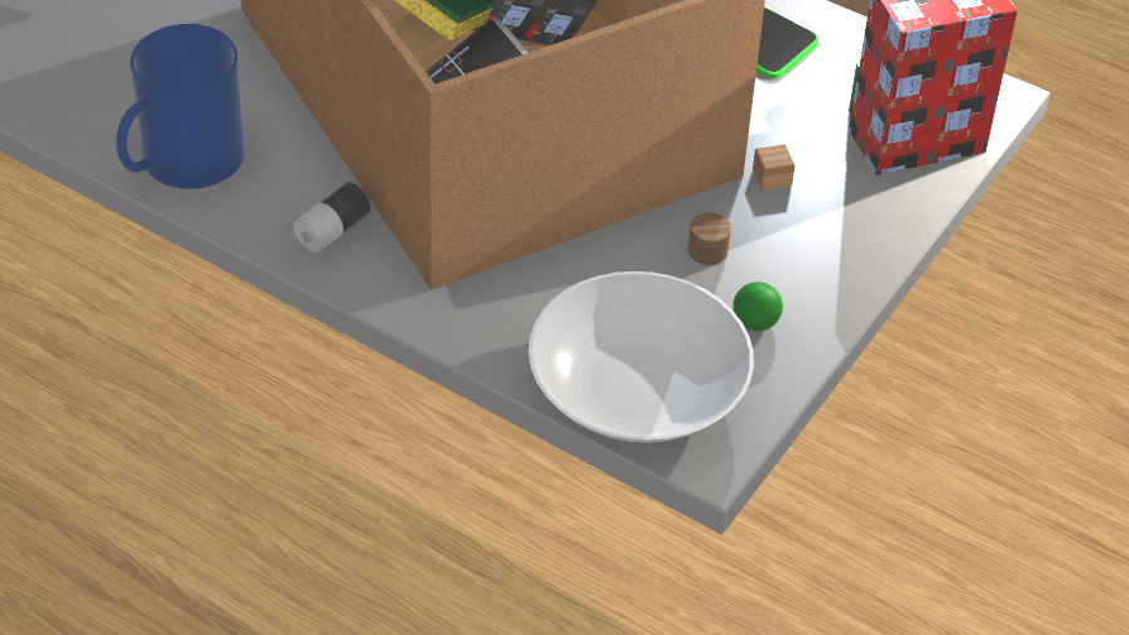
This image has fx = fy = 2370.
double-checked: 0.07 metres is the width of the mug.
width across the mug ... 0.07 metres
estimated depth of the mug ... 1.45 metres
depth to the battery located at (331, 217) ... 1.44 metres
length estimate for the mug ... 0.1 metres
